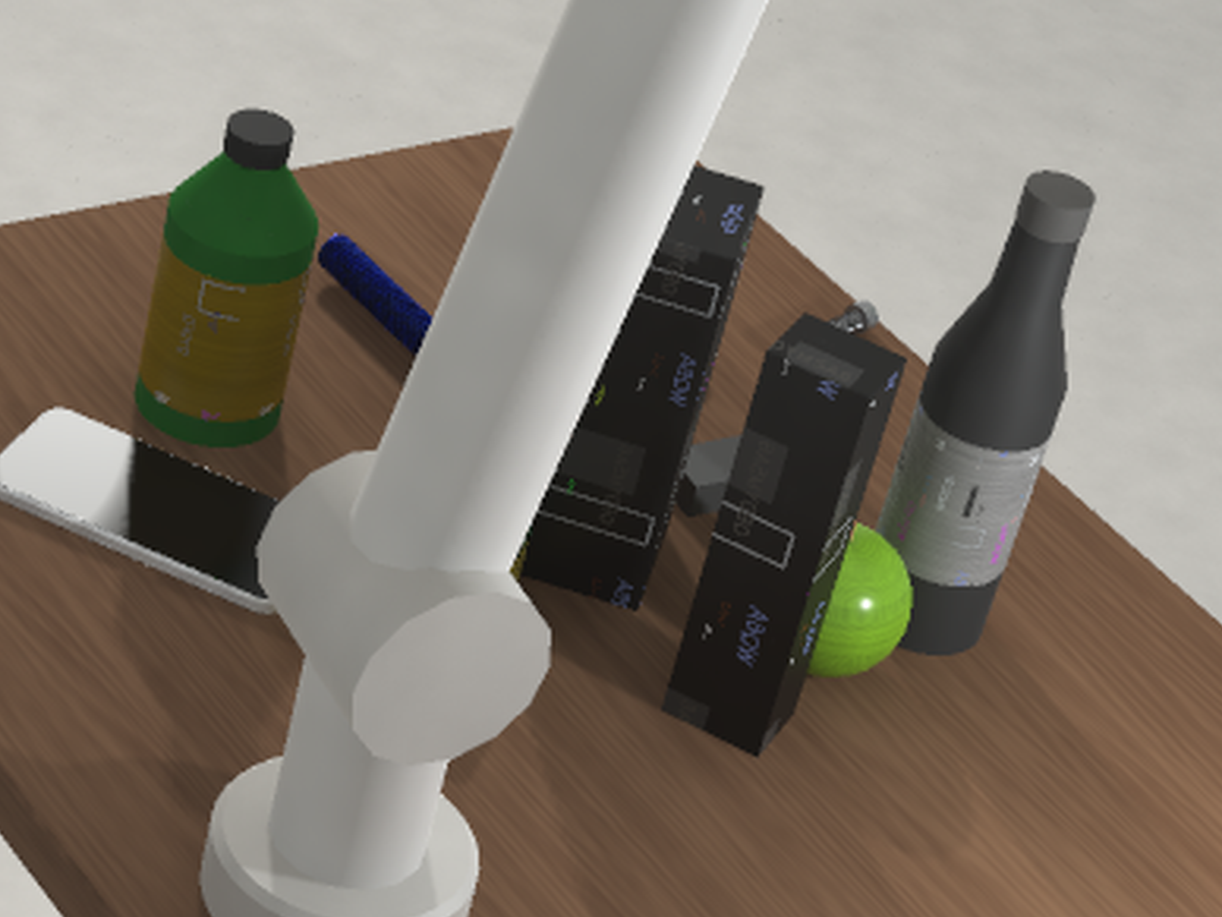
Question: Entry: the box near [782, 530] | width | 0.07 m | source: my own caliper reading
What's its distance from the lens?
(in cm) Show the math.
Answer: Real size = 7.0 cm (from the question)
Edges: (718, 514), (841, 553)
Apparent size = √((841 − 718)² + (553 − 514)²) = 129 px
Focal length ≈ 3890 px
Depth = focal length × real size ÷ apparent size = 3890 × 7.0 ÷ 129 = 211.1 cm
